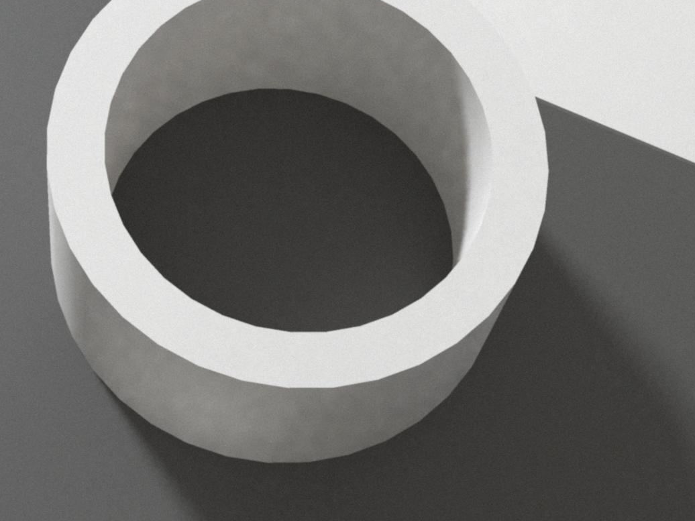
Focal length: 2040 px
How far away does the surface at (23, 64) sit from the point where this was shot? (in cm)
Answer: approx. 45.1 centimeters
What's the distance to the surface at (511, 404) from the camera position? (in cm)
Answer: approx. 43.4 centimeters
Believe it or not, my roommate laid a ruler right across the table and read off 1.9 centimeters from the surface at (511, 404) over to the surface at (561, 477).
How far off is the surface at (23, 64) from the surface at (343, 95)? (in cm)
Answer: approx. 7.2 centimeters
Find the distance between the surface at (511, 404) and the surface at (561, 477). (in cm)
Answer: 1.9 centimeters
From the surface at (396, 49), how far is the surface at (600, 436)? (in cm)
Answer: approx. 9.4 centimeters
